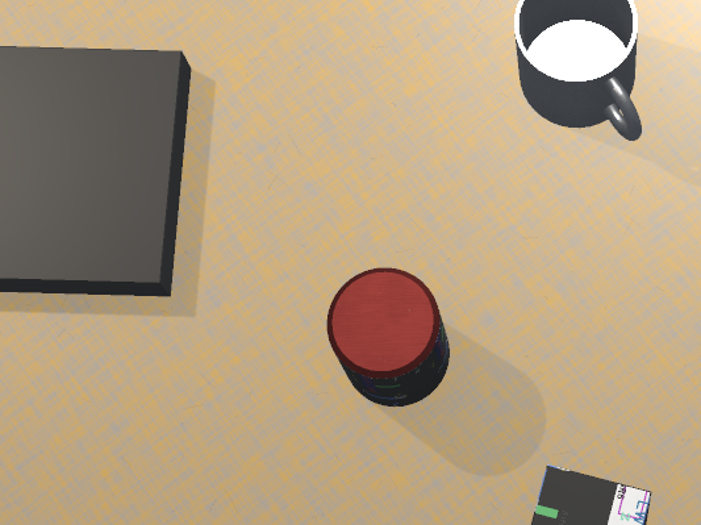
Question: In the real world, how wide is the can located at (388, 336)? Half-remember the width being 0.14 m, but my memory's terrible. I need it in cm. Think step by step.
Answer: Distance from the camera ≈ 144.5 cm
Endpoints: (339, 362), (438, 313)
Size in pixels = √((438 - 339)² + (362 - 313)²) = 110 px
Focal length ≈ 2220 px
Actual size = distance from the camera × size in pixels / focal length = 144.5 × 110 / 2220 = 7.2 cm
